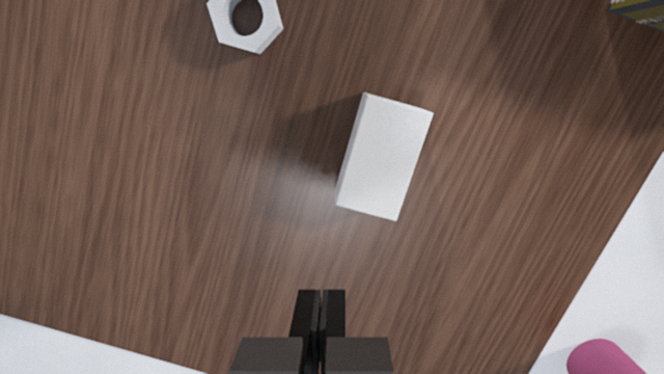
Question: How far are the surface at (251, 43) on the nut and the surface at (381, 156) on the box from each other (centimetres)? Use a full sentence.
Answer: A straight line from the surface at (251, 43) on the nut to the surface at (381, 156) on the box would be 8.9 cm long.

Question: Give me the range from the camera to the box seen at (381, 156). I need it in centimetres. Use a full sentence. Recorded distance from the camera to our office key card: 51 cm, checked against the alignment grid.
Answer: The z-distance from the camera to the box seen at (381, 156) is 19.9 cm.

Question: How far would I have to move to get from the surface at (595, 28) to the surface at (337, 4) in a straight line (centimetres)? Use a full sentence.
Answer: A straight line from the surface at (595, 28) to the surface at (337, 4) would be 14.1 cm long.

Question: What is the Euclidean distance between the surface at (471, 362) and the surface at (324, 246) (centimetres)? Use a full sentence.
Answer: Going straight from the surface at (471, 362) to the surface at (324, 246) covers 13.7 cm.

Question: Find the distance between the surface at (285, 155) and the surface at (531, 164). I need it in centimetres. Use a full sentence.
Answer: The vector from the surface at (285, 155) to the surface at (531, 164) has a length of 14.8 cm.

